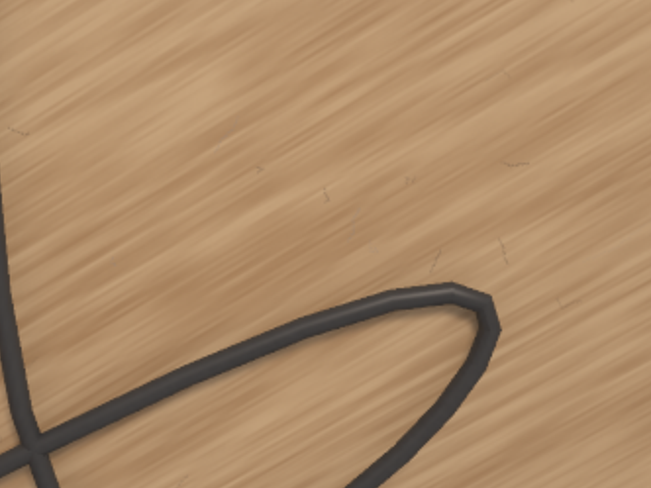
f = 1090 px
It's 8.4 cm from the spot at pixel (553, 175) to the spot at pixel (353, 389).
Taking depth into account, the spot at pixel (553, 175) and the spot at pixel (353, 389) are 8.4 cm apart.
